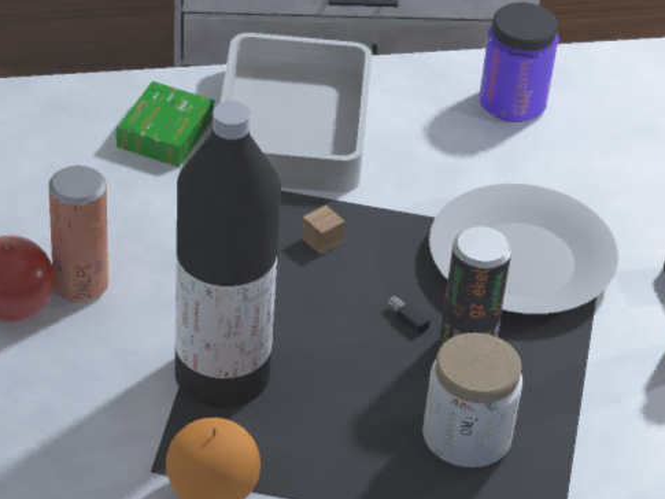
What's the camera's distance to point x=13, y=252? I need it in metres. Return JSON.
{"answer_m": 1.88}

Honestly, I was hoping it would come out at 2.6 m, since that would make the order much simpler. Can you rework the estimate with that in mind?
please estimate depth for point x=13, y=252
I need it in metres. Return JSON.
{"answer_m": 1.88}

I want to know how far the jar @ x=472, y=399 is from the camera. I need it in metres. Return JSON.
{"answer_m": 1.76}

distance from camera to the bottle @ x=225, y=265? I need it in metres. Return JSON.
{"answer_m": 1.73}

